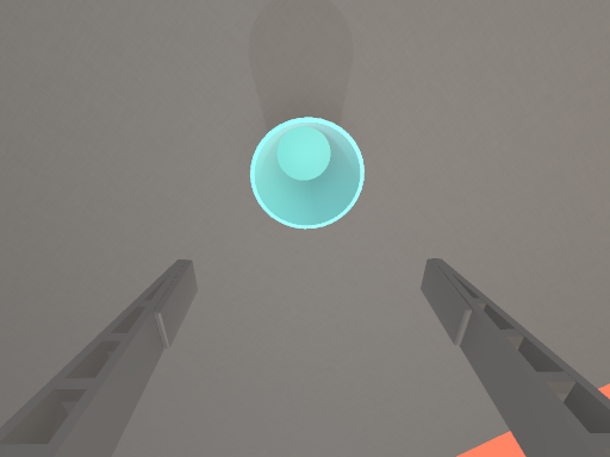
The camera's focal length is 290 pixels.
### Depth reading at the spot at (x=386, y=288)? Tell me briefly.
The spot at (x=386, y=288) sits 38.3 cm from the camera.

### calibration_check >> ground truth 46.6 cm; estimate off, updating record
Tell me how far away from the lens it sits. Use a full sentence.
Measured from the camera, the spot at (x=386, y=288) is 46.6 cm away.

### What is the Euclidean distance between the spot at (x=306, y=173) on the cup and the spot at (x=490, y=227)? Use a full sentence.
The straight-line distance between the spot at (x=306, y=173) on the cup and the spot at (x=490, y=227) is 28.2 cm.

